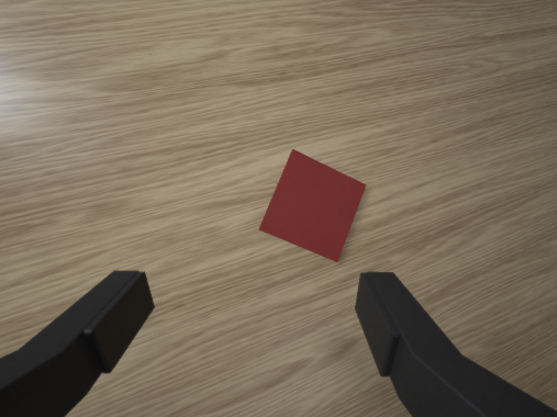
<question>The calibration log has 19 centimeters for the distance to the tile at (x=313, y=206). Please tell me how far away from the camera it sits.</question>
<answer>The stated value is 19 centimeters.</answer>
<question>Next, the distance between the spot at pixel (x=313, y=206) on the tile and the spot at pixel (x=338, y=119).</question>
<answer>Straight line: 8.3 centimeters.</answer>
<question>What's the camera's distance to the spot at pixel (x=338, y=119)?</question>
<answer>20.2 centimeters.</answer>
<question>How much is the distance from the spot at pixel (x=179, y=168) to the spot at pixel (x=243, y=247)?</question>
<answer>7.9 centimeters</answer>
